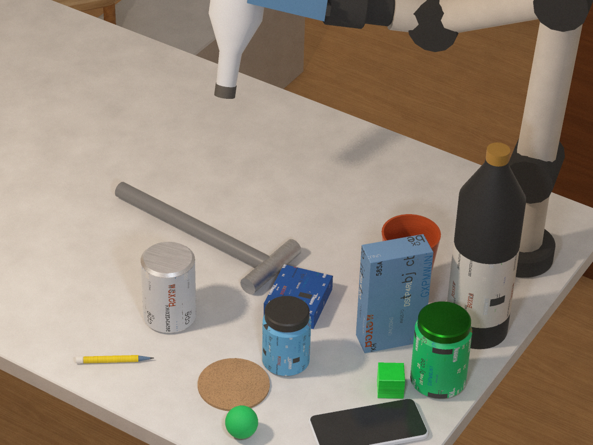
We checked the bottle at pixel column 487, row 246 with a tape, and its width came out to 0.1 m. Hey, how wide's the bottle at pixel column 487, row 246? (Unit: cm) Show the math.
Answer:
Actual size ≈ 10.0 cm (given)
There's nothing to calculate: the width is 10.0 cm.
